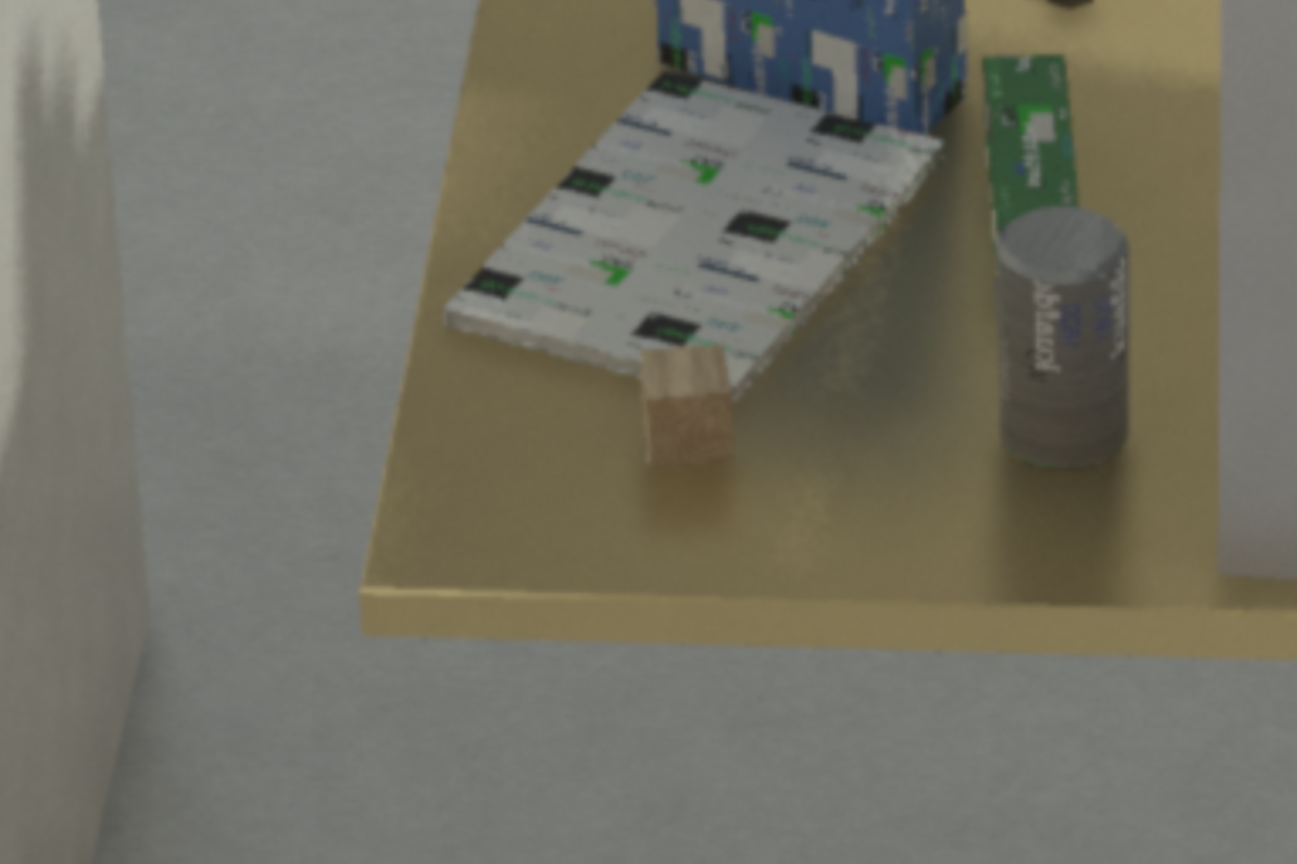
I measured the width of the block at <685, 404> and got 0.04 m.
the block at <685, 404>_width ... 0.04 m.
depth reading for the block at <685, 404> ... 3.72 m.
